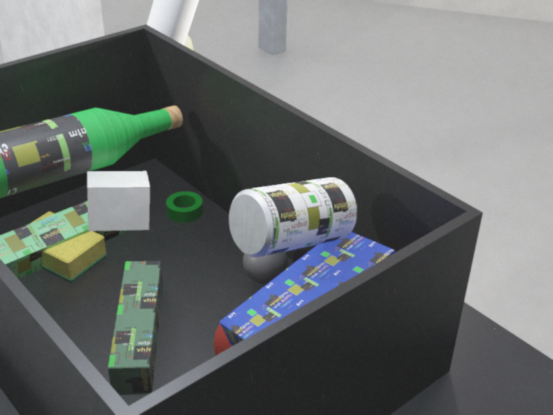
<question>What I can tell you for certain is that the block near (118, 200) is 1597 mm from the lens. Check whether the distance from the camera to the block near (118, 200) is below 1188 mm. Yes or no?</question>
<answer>no</answer>
